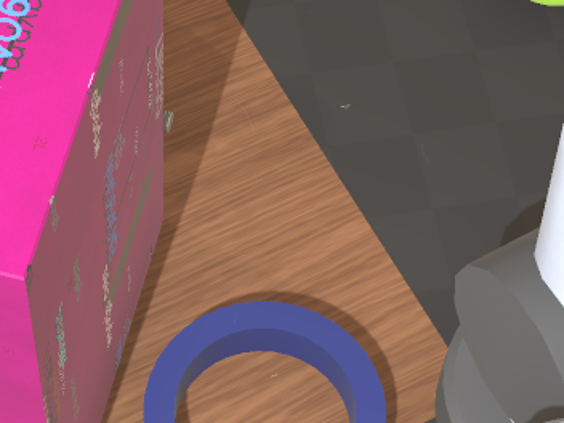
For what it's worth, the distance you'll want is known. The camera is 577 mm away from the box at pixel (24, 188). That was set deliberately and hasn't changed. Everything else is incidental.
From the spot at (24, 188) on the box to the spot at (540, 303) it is 203 mm.
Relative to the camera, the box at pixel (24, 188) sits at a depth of 577 mm.
